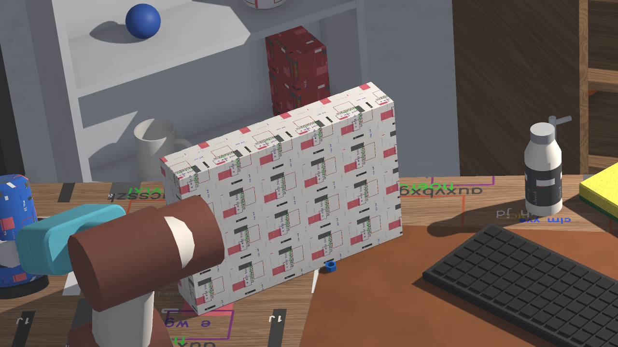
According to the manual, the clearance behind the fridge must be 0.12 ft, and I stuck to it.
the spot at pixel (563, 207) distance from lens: 8.5 ft
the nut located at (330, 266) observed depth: 8.3 ft
